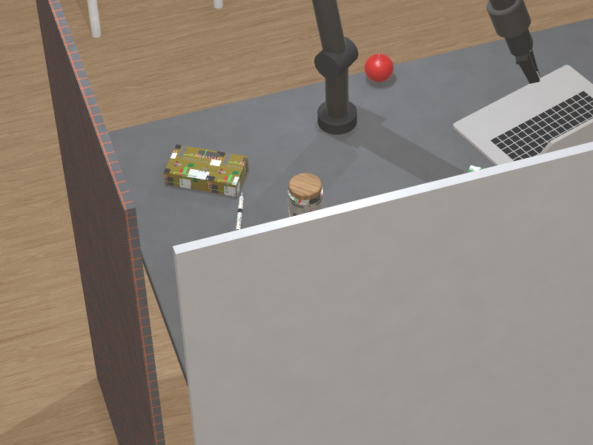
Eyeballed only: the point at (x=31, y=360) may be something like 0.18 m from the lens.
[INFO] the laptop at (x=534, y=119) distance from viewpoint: 4.05 m
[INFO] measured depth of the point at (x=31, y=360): 4.68 m
